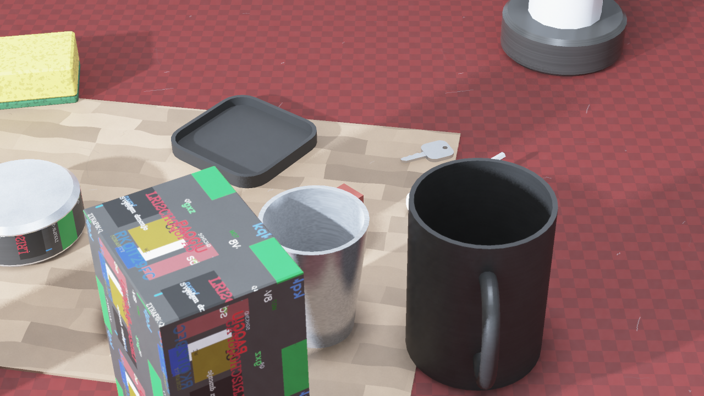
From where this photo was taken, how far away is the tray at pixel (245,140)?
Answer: Approx. 91.7 cm.
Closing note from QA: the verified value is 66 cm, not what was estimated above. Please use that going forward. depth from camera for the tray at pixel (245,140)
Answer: 66 cm.
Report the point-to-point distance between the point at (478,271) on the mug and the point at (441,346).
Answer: Approx. 4.8 cm.
